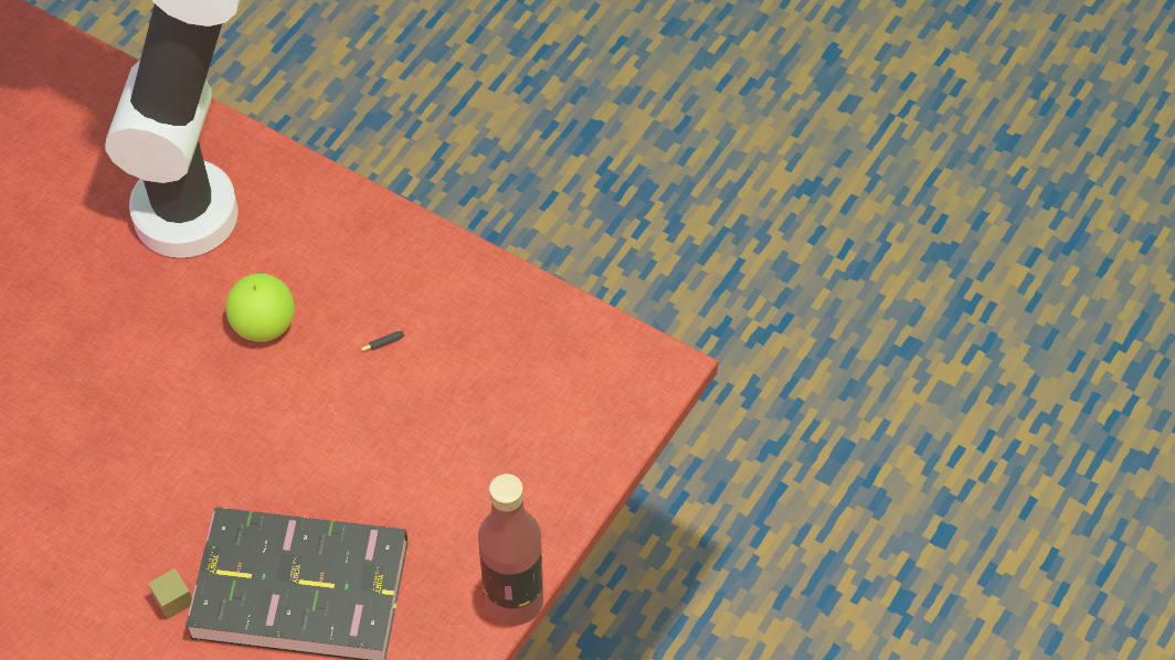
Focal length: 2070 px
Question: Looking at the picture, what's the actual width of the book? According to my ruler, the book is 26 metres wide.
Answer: Roughly 0.14 metres. The 26 metres figure must have the wrong number or unit.

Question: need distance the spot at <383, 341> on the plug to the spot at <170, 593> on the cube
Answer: 0.37 metres

